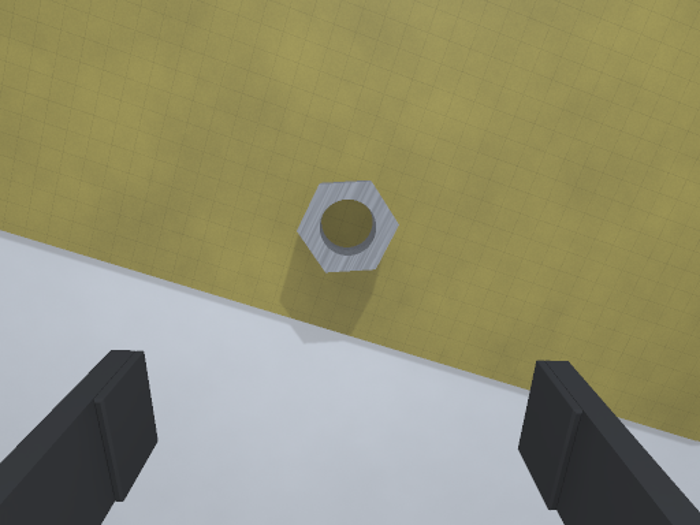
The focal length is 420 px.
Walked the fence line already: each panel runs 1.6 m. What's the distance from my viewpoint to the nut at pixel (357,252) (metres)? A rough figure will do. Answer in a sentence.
Measured from the camera, the nut at pixel (357,252) is 0.19 m away.

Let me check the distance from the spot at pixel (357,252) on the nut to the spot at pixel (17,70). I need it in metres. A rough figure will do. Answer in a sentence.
Between the spot at pixel (357,252) on the nut and the spot at pixel (17,70), the distance is 0.17 m.

